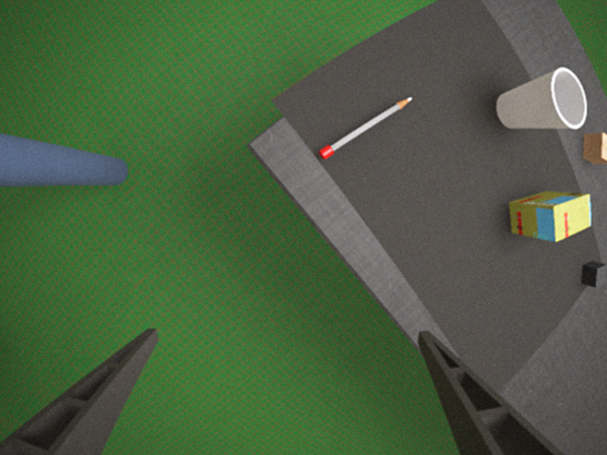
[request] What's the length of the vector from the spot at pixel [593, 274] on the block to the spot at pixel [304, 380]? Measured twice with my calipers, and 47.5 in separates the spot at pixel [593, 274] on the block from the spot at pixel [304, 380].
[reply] 47.5 in.
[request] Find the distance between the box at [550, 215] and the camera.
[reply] About 14.6 in.
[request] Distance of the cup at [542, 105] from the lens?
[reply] About 13.2 in.
